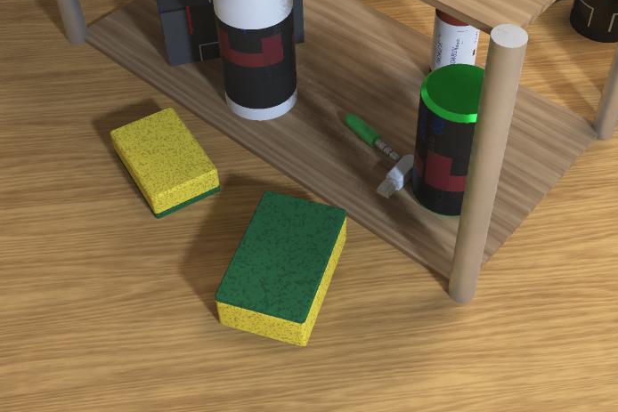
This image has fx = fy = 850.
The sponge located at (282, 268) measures 7.7 centimeters across.
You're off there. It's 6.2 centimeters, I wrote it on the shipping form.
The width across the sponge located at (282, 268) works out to 6.2 centimeters.
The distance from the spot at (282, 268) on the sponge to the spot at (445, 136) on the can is 13 centimeters.
